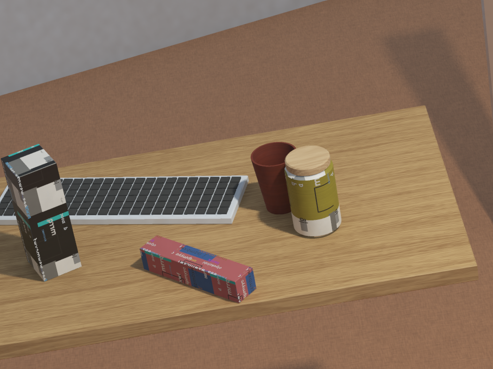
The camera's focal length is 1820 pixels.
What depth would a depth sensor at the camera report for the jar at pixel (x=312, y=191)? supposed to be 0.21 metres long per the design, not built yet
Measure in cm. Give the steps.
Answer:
Real size ≈ 14.8 cm
Edges: (305, 146), (320, 236)
Size in pixels = sqrt((320 - 305)^2 + (236 - 146)^2) = 91 px
Depth = focal length * real size / size in pixels = 1820 * 14.8 / 91 = 296.0 cm
